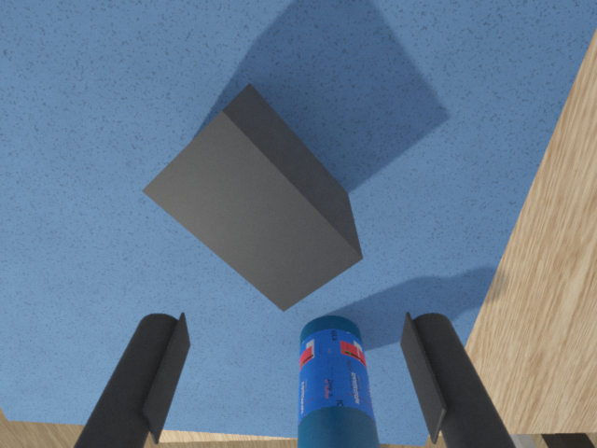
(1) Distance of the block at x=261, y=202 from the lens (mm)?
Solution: 158 mm.
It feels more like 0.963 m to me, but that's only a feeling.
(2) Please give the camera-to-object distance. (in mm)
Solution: 158 mm.
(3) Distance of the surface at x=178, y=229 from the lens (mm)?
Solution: 254 mm.
